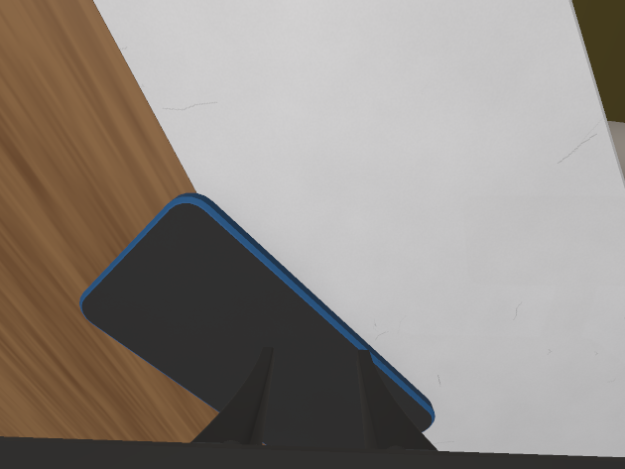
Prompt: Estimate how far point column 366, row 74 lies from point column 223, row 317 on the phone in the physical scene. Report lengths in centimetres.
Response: Approx. 10.5 cm.

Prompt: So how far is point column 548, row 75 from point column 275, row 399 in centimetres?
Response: Approx. 16.5 cm.

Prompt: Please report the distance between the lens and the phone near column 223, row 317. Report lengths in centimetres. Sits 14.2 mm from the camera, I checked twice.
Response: About 14.2 cm, going by the photo. Is 14.2 mm a typo?

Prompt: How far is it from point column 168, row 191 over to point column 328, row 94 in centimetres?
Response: Approx. 6.8 cm.

